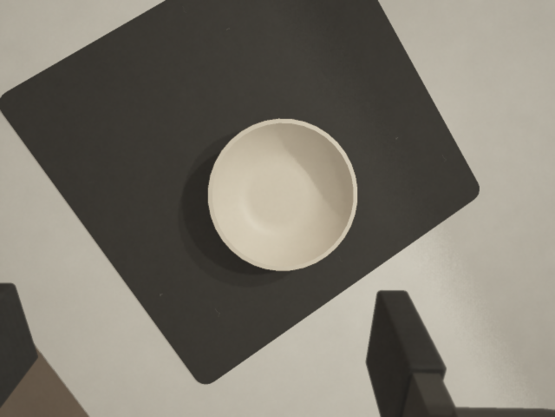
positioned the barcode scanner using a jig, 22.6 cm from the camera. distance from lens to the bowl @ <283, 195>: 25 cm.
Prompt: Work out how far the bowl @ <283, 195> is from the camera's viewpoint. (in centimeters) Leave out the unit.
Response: 25

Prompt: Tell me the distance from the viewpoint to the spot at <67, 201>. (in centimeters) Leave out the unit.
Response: 23.3

